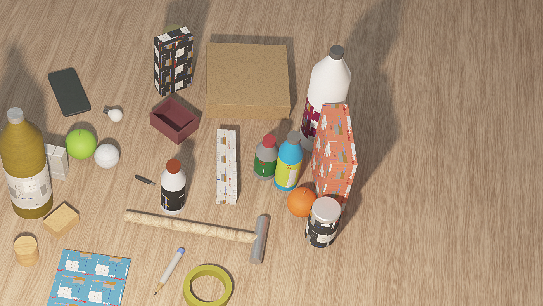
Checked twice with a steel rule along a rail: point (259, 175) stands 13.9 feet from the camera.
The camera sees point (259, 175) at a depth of 13.9 feet.
